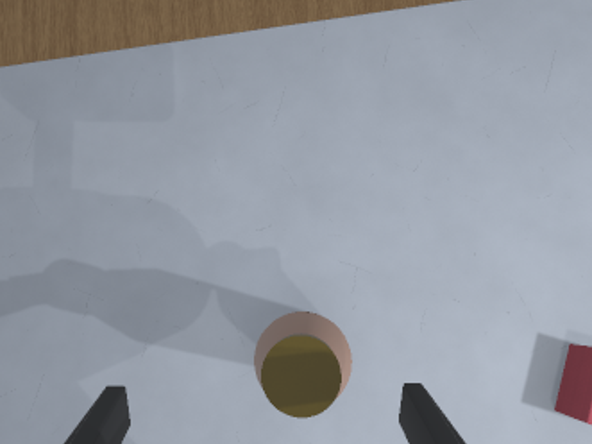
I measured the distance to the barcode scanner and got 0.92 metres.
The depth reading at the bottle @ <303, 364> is 0.138 metres.
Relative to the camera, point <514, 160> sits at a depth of 0.312 metres.
